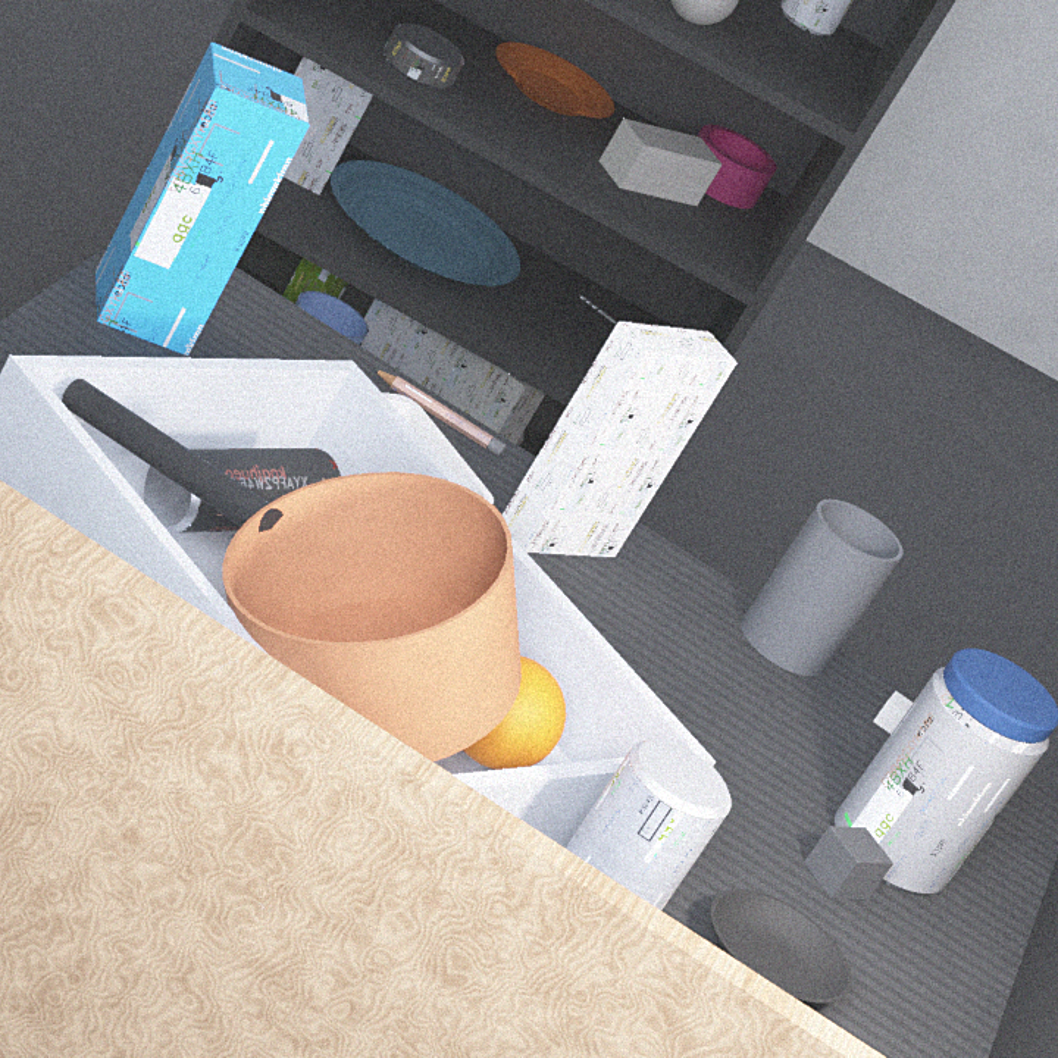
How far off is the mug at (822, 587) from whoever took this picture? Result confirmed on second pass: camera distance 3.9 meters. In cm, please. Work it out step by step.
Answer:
Depth = 390.0 cm (from the question)
So the depth is 390.0 cm.
